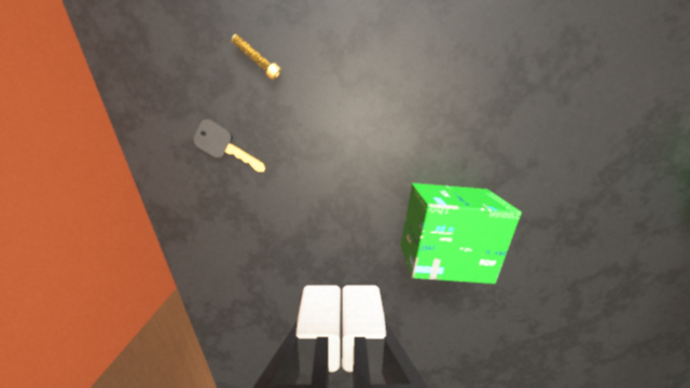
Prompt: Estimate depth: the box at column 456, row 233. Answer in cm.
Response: approximately 17 centimeters

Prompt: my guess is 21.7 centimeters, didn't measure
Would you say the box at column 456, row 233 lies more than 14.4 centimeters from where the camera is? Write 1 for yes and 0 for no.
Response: 1

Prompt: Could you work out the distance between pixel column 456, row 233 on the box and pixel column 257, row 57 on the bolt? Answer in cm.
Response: approximately 17.2 centimeters

